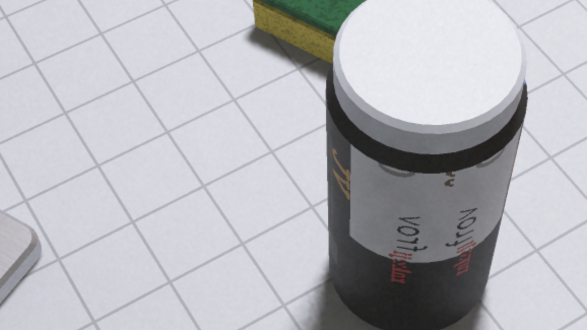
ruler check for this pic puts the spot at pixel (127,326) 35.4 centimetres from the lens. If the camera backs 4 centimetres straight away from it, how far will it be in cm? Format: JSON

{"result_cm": 39.4}

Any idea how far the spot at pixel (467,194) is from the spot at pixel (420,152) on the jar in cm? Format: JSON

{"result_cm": 2.2}

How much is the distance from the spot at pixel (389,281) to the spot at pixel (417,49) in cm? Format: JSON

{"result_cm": 7.7}

